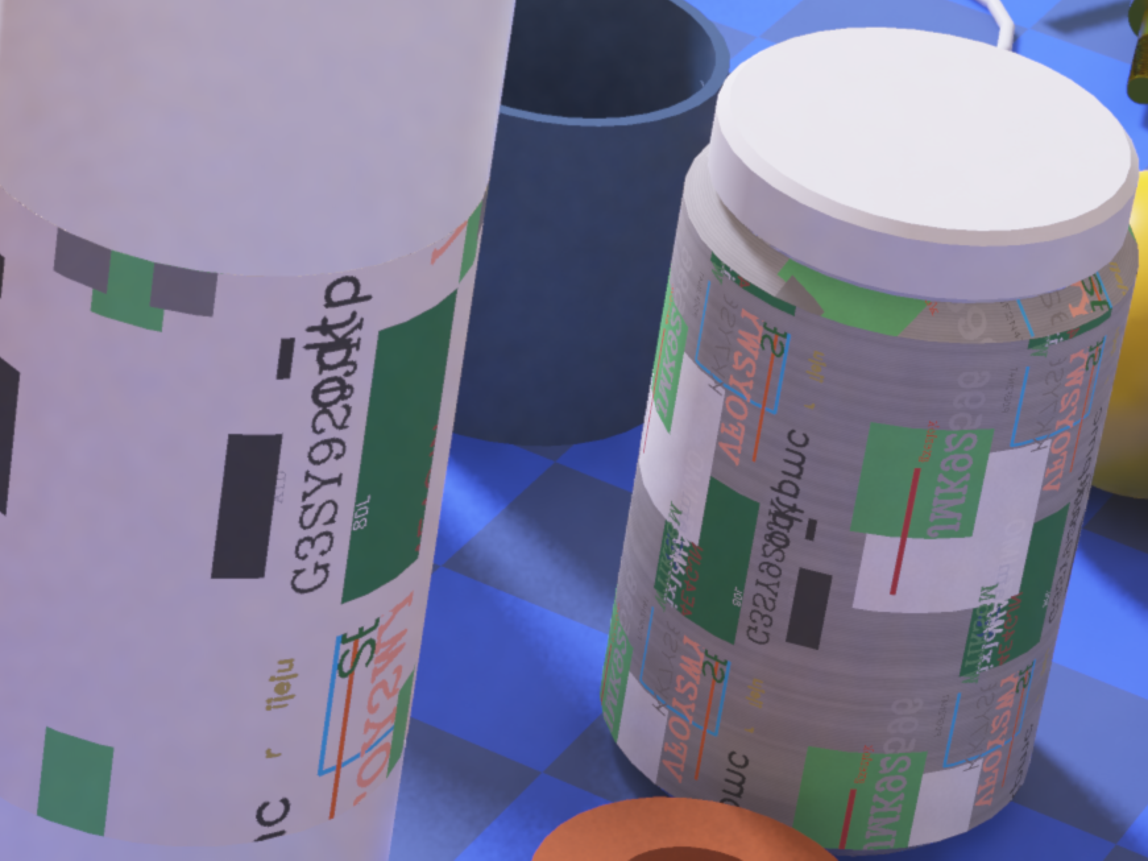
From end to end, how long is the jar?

149 mm.

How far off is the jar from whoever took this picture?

997 mm.

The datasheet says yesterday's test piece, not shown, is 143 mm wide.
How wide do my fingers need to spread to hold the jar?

82 mm.

